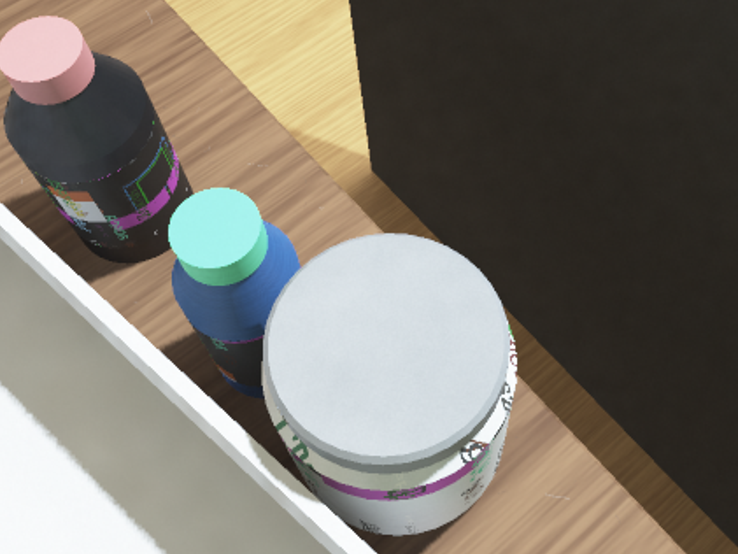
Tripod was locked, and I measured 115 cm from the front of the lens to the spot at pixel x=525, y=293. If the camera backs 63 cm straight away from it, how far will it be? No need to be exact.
That would be 178 cm.
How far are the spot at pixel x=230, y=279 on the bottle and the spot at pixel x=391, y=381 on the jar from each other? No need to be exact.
7 cm
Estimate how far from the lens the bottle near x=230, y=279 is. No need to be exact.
The depth is 34 cm.
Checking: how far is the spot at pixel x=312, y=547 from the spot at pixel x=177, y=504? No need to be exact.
6 cm
